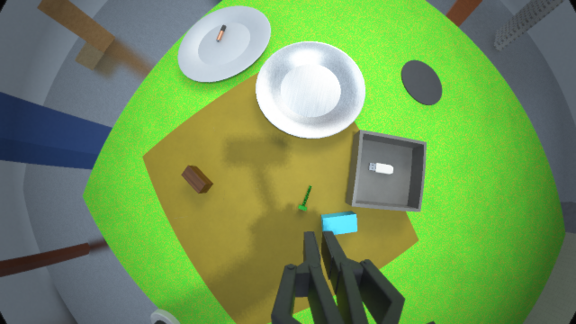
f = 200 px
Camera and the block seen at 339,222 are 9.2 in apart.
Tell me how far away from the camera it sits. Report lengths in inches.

9.2 in.

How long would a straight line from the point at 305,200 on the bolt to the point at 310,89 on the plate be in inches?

6 in.

